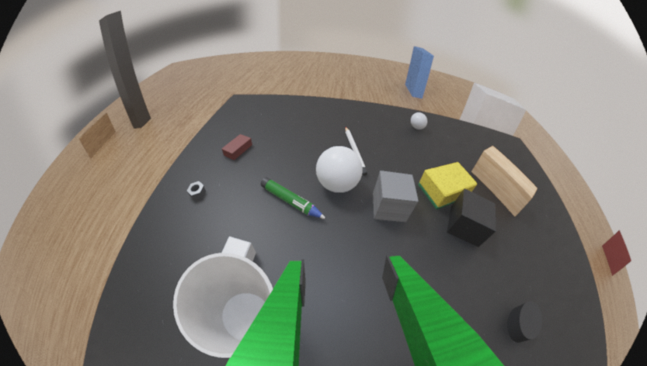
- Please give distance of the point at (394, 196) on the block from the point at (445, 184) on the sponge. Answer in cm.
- 10.9cm
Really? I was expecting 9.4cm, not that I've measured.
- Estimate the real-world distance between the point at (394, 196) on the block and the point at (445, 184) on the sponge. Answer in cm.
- 10.9cm
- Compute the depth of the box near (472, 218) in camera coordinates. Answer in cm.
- 24.3cm
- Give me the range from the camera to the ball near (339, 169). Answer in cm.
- 28cm
